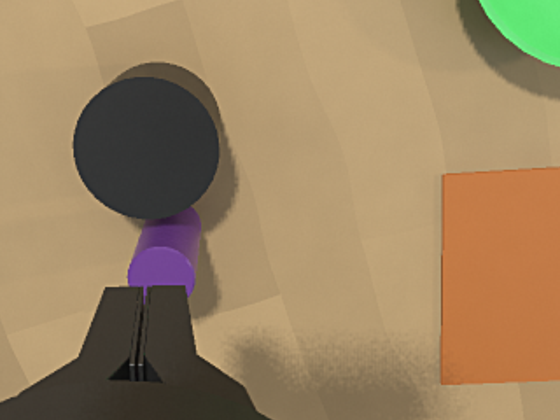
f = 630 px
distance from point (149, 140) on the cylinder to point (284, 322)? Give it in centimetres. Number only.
12.8

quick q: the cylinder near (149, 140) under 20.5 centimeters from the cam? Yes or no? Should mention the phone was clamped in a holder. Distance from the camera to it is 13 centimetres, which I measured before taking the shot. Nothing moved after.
Yes.

